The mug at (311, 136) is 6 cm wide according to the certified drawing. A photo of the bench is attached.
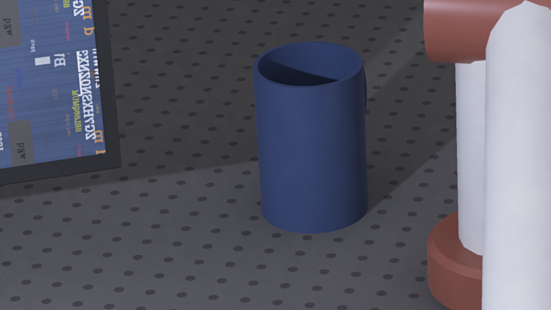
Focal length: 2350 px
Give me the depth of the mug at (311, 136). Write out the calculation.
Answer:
Actual size ≈ 6.0 cm (given)
Edge pixels: (257, 140), (365, 134)
Size in the image = √((365 − 257)² + (140 − 134)²) = 108 px
Distance = focal length × actual size ÷ size in the image = 2350 × 6.0 ÷ 108 = 130.6 cm
